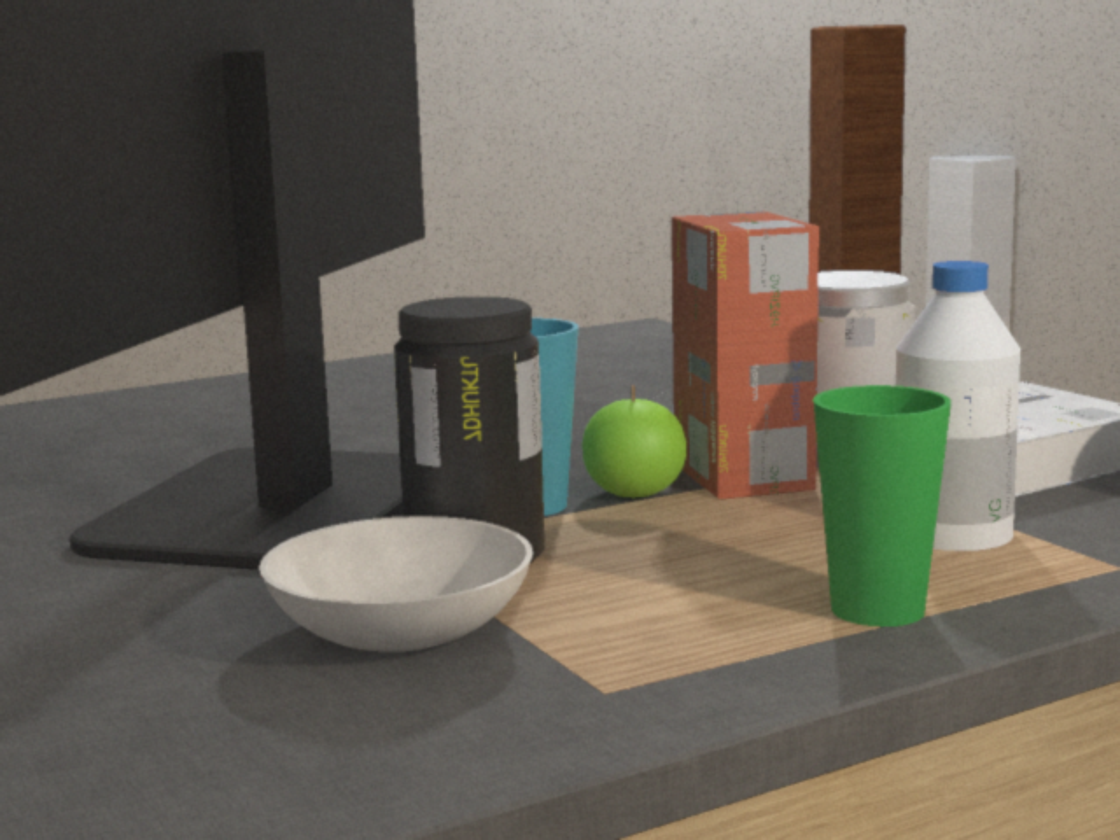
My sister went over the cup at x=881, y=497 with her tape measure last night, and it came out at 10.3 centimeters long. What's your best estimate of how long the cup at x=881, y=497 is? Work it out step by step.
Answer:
Actual size = 10.3 cm (as stated)
No estimate is needed, so the answer is 10.3 cm.
